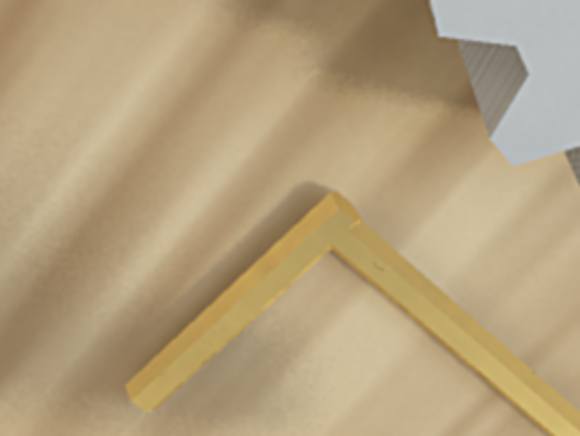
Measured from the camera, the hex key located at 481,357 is 110 mm away.
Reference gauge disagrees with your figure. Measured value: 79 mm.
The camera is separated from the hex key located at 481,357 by 79 mm.
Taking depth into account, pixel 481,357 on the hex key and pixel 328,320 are 11 mm apart.
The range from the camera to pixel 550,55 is 57 mm.
